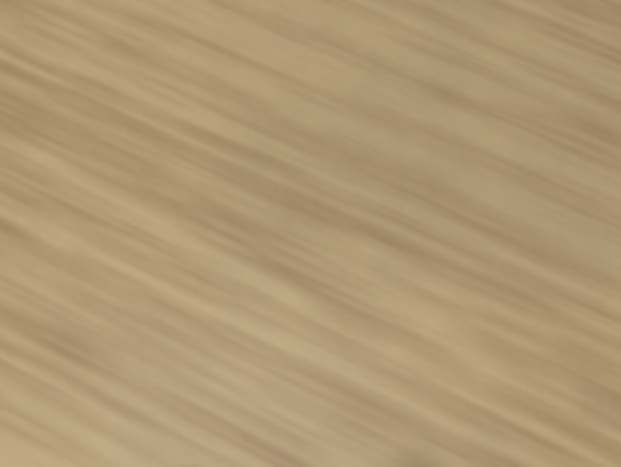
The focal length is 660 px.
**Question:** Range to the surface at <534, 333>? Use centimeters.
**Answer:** roughly 23.1 cm

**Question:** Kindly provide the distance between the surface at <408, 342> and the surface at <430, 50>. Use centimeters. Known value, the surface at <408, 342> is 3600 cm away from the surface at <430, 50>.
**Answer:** It looks closer to 13 cm, so I'd double-check that 3600 cm.

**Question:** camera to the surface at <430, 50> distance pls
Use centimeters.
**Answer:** roughly 29.3 cm

